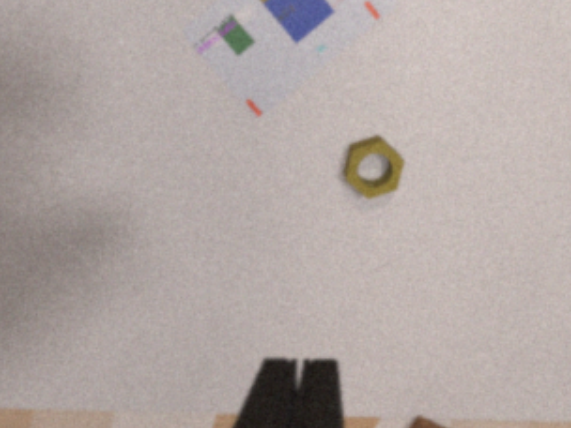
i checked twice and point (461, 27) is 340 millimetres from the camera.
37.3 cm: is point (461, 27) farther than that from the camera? Nope.
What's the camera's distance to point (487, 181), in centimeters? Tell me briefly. 36.2 cm from the camera.
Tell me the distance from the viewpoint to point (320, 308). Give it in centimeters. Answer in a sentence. It's 37.8 cm away.
